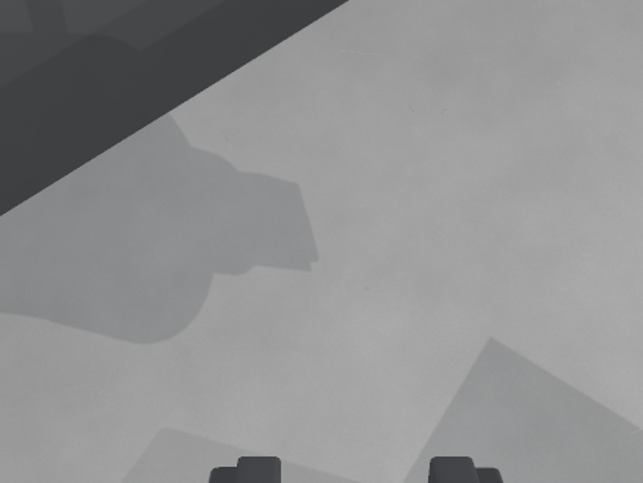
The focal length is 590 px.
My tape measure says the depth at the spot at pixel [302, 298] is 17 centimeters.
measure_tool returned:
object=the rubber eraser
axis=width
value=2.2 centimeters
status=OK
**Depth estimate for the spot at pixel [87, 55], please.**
27.1 centimeters

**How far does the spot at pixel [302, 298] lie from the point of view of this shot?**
17 centimeters

